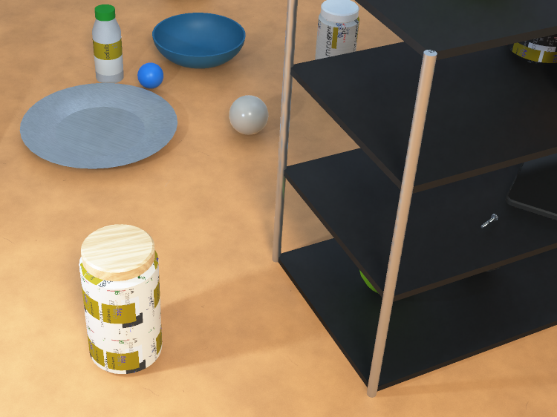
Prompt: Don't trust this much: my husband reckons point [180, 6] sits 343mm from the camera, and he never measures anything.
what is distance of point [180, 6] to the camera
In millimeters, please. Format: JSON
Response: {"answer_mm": 1601}

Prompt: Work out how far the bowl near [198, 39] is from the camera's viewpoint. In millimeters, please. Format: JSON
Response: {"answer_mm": 1491}

